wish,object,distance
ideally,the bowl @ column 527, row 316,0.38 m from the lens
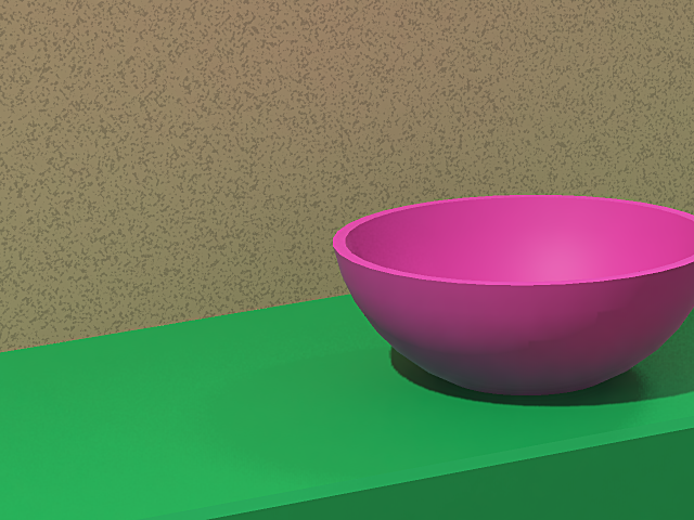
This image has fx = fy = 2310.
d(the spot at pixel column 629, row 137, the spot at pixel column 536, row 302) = 0.172 m
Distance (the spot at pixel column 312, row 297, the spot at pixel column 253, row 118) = 0.054 m
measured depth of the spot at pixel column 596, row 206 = 0.589 m
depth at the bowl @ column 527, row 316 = 0.512 m
